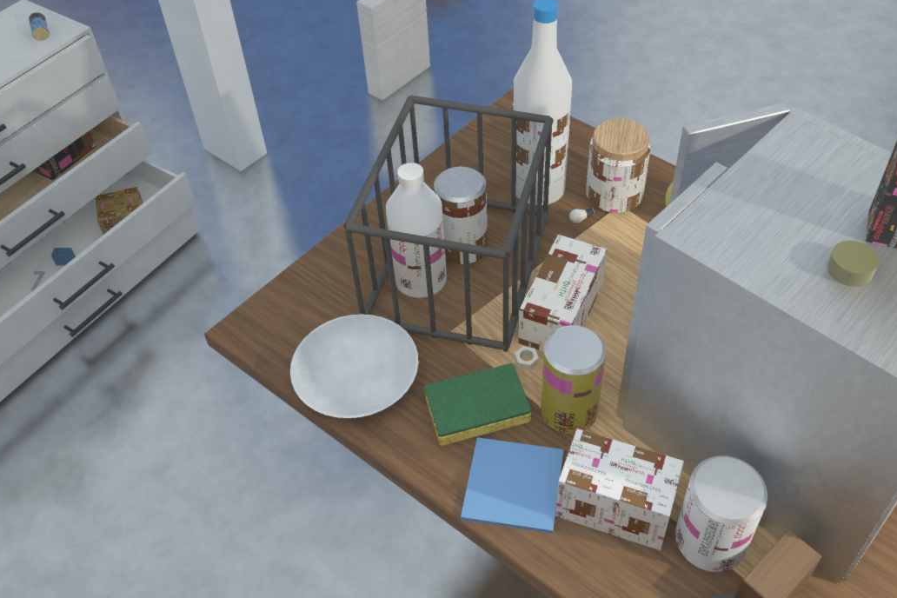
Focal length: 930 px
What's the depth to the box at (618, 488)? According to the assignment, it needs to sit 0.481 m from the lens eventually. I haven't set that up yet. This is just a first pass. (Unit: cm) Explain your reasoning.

Actual size ≈ 11.3 cm
Endpoints: (562, 472), (672, 505)
Size in the image = √((672 - 562)² + (505 - 472)²) = 115 px
Depth = focal length × actual size / size in the image = 930 × 11.3 / 115 = 91.4 cm
